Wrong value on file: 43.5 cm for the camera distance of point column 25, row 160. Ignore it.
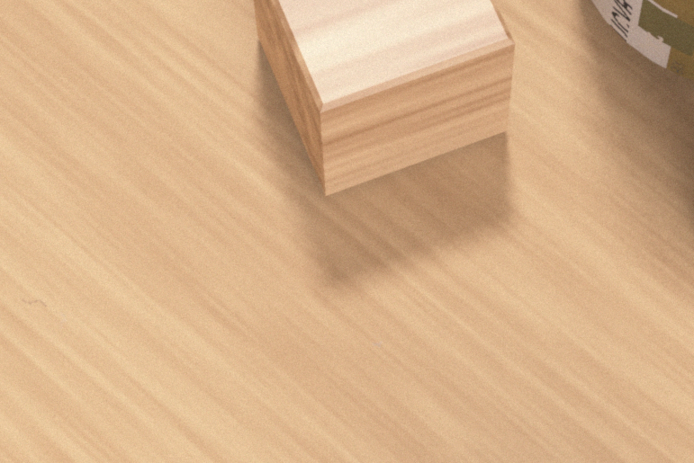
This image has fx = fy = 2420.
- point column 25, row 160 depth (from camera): 52.3 cm
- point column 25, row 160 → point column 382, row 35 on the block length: 8.8 cm
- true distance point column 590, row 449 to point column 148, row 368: 9.3 cm
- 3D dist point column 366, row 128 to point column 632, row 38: 6.7 cm
